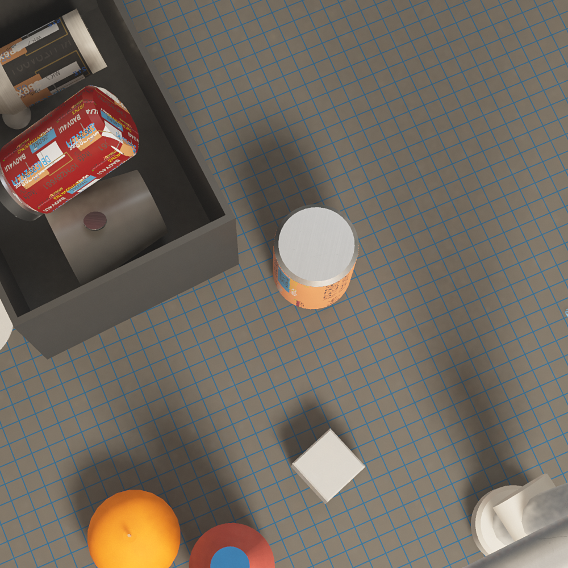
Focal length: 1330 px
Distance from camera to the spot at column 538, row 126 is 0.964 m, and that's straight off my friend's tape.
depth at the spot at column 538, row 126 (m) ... 0.964
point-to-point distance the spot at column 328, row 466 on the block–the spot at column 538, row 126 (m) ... 0.294
